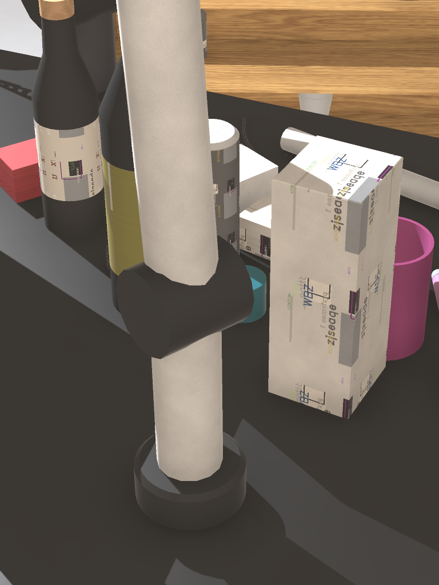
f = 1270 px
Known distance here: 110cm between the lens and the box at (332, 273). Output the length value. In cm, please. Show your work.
Depth = 110.0 cm (given)
Endpoints: (317, 408), (339, 141)
Size in the image = √((339 − 317)² + (408 − 141)²) = 268 px
Physical size = depth × size in the image ÷ focal length = 110.0 × 268 ÷ 1270 = 23.2 cm
